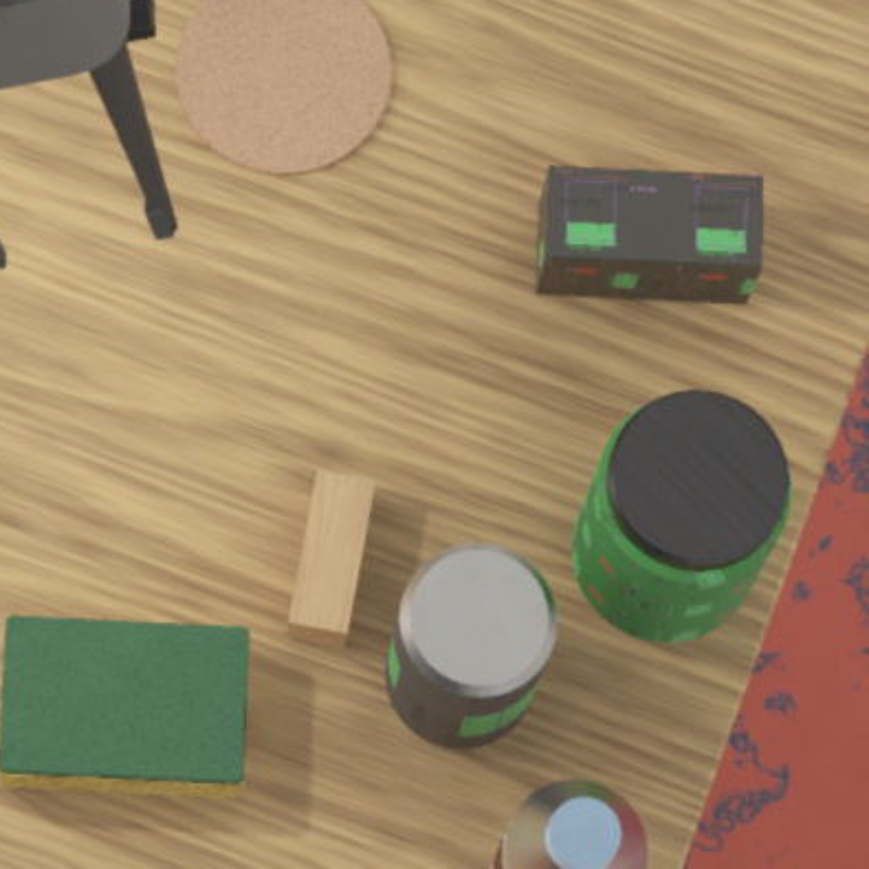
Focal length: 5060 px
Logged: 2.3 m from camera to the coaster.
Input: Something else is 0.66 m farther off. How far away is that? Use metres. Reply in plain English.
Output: Going by the figure you gave, it's 2.96 m.
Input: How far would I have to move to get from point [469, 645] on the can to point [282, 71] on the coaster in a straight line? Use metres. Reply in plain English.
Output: Straight line: 0.32 m.
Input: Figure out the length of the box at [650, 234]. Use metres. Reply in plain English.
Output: 0.1 m.
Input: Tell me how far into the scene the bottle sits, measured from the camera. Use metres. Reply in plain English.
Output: The depth is 2.08 m.
